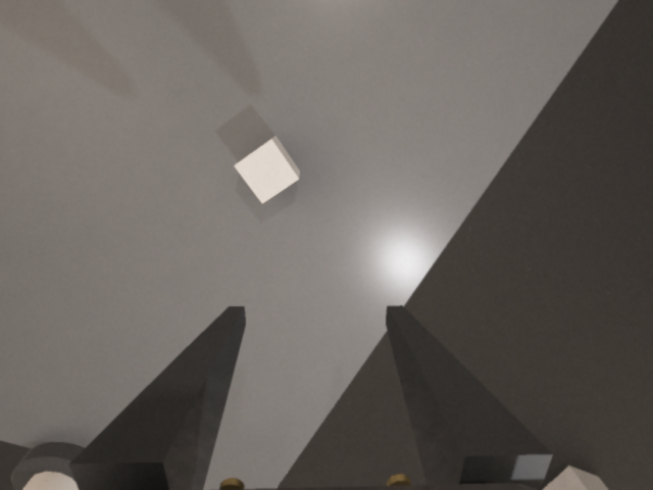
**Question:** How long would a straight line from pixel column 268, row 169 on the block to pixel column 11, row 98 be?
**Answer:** Approximately 19.5 centimetres.

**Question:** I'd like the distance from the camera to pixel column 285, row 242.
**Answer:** It's roughly 29.9 centimetres from the lens.

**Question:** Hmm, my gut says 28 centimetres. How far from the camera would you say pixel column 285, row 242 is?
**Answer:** About 29.9 centimetres.

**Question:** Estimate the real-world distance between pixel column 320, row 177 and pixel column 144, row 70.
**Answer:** My estimate is 14.9 centimetres.

